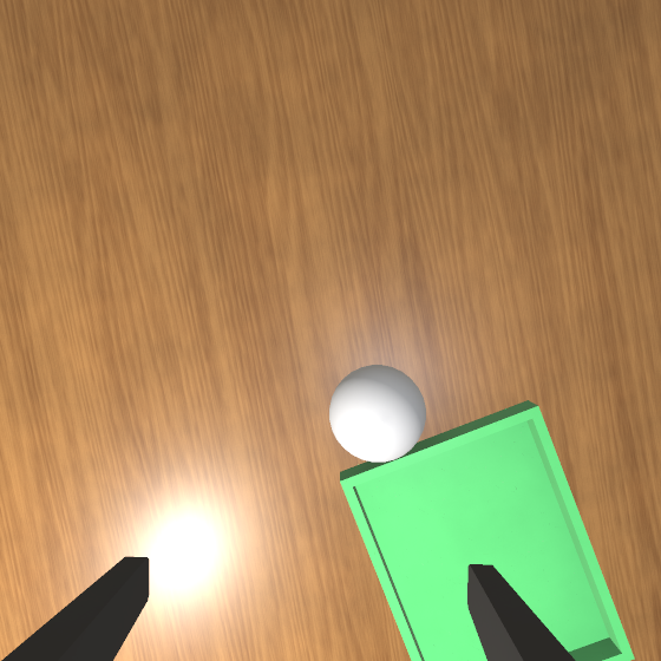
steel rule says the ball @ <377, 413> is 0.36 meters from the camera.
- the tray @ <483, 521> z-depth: 0.427 meters
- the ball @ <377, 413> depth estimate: 0.36 meters
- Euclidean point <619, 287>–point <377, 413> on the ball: 0.212 meters
